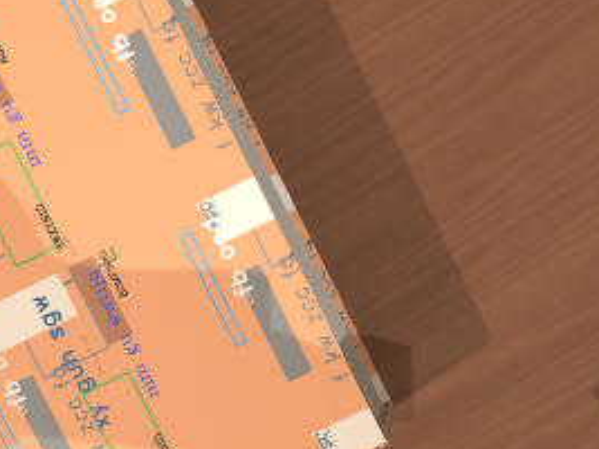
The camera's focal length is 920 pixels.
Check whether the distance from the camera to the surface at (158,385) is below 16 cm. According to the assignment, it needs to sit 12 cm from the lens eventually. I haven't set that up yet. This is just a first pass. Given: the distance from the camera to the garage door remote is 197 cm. no
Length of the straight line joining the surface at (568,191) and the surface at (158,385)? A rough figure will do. 10 cm
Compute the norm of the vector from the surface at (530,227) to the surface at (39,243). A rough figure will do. 11 cm
